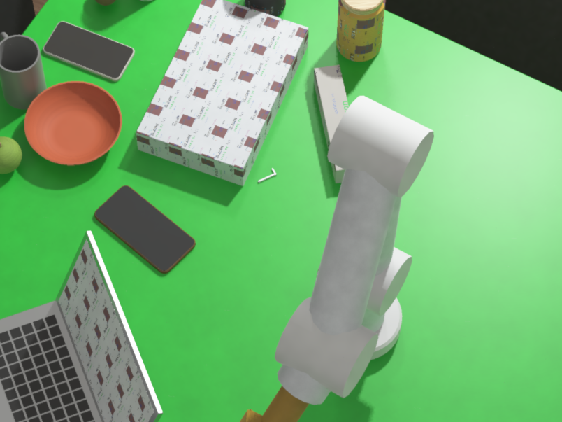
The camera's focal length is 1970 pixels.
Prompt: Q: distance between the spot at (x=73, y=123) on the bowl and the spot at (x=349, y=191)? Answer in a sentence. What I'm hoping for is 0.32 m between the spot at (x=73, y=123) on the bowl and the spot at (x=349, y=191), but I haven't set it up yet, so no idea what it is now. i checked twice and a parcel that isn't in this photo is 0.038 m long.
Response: The segment joining the spot at (x=73, y=123) on the bowl and the spot at (x=349, y=191) has a length of 0.76 m.

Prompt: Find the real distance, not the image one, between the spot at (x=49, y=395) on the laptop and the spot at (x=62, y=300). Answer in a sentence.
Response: A string stretched from the spot at (x=49, y=395) on the laptop to the spot at (x=62, y=300) would measure 0.15 m.

